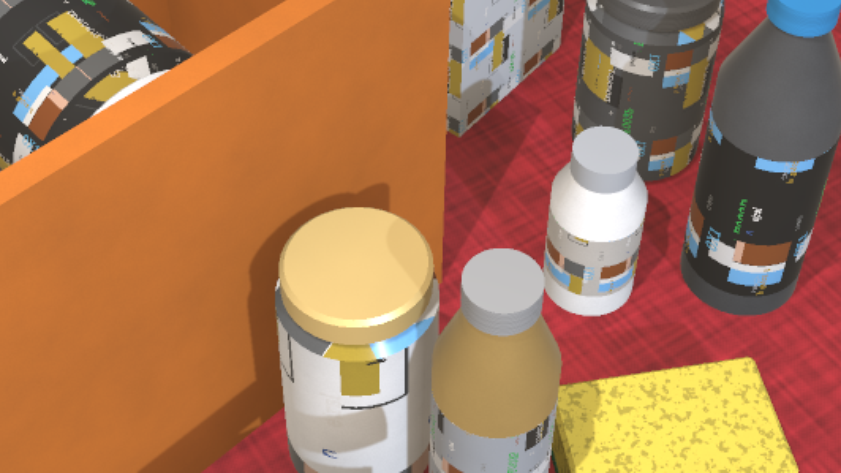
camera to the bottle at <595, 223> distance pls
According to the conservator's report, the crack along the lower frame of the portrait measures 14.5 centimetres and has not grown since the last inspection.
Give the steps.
Real span ~ 4.4 cm
Edges: (548, 215), (642, 226)
Span in the image = sqrt((642 - 548)**2 + (226 - 215)**2) = 95 px
Focal length ~ 1500 px
Depth = focal length * real span / span in the image = 1500 * 4.4 / 95 = 69.5 cm
